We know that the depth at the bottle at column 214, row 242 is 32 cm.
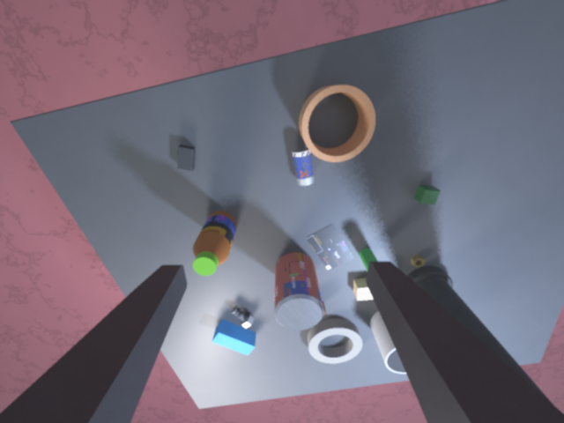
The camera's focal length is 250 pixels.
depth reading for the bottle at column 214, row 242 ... 32 cm
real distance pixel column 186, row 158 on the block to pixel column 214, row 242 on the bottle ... 12.3 cm
